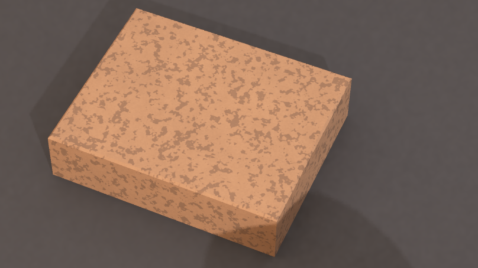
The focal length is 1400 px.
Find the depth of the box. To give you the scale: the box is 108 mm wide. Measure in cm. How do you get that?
True span = 10.8 cm (as stated)
Opposite edges: (86, 83), (319, 169)
Span in the image = sqrt((319 - 86)**2 + (169 - 83)**2) = 248 px
Distance = focal length * true span / span in the image = 1400 * 10.8 / 248 = 61.0 cm
